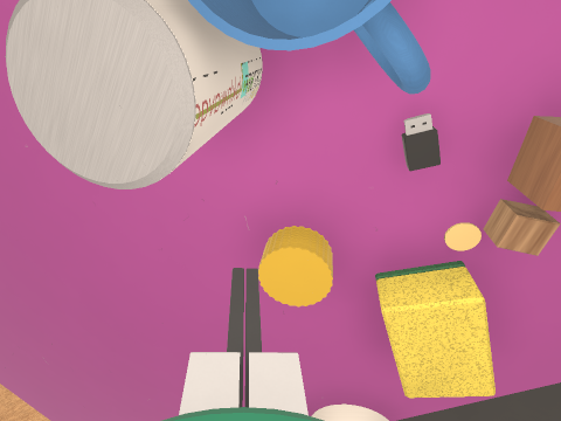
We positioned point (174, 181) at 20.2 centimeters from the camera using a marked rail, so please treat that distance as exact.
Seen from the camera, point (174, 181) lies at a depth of 20.2 centimeters.
